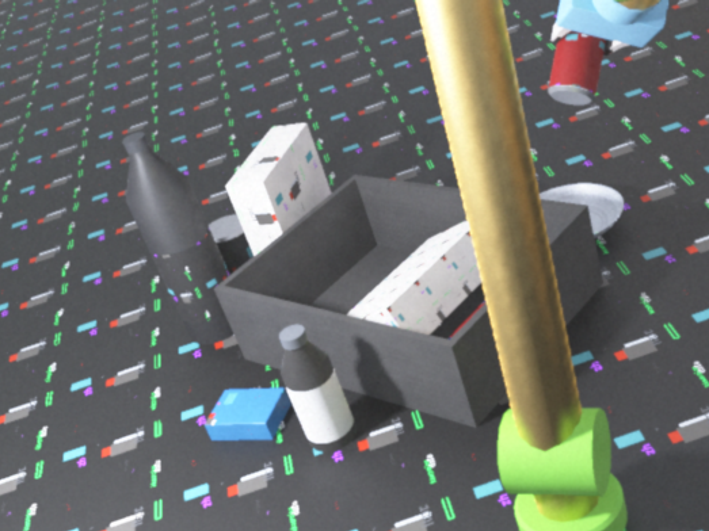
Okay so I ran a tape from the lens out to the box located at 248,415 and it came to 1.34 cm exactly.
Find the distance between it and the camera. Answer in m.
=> It looks closer to 1.34 metres, so I'd double-check that 1.34 cm.
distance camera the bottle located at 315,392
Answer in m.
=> about 1.24 metres
